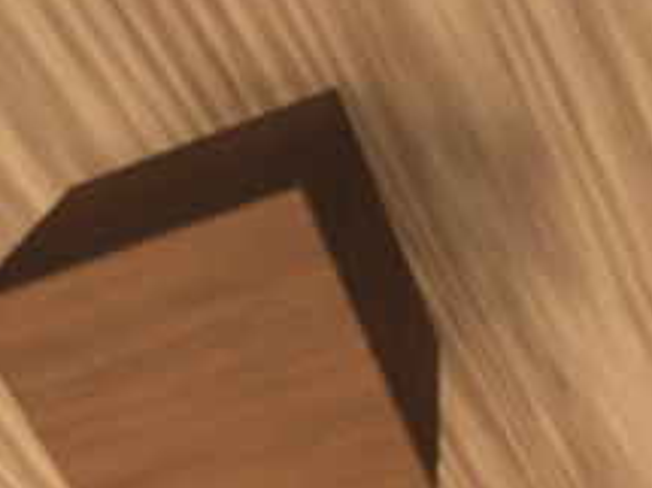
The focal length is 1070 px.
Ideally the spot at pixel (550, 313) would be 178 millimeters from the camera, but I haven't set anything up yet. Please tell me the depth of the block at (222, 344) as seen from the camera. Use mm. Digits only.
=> 165
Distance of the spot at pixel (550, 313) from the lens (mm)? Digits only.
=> 221
